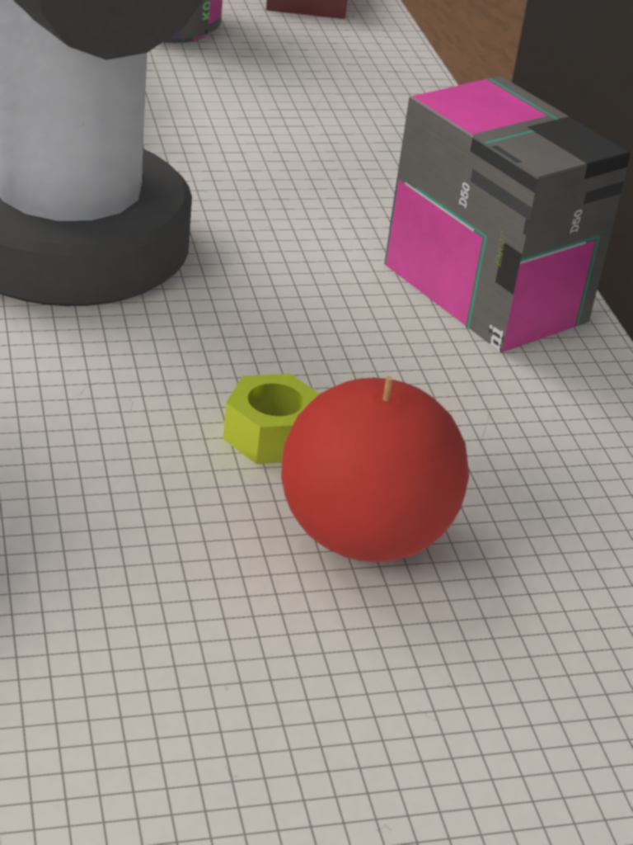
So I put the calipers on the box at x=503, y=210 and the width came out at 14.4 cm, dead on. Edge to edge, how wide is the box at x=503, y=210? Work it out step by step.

Physical size = 14.4 cm (given)
No estimate is needed, so the answer is 14.4 cm.
